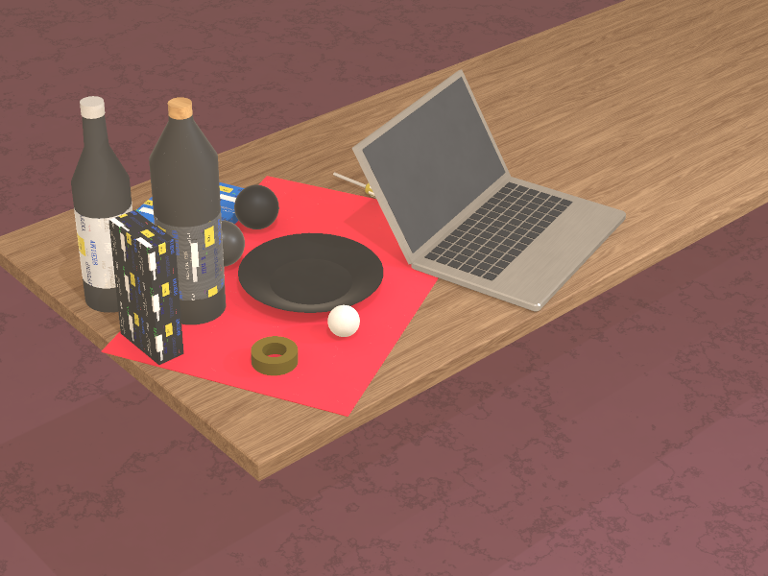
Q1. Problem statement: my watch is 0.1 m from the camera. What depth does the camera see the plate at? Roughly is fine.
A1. Close to 2 m.

